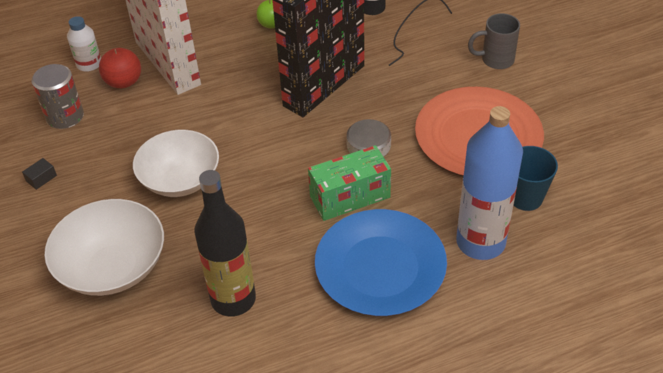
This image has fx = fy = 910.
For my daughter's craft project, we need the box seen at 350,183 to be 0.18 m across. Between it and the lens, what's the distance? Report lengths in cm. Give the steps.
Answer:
Real size: about 9.8 cm
Opposite edges: (341, 156), (359, 207)
Apparent size = sqrt((359 - 341)^2 + (207 - 156)^2) = 54 px
Depth = focal length * real size / apparent size = 910 * 9.8 / 54 = 165.1 cm
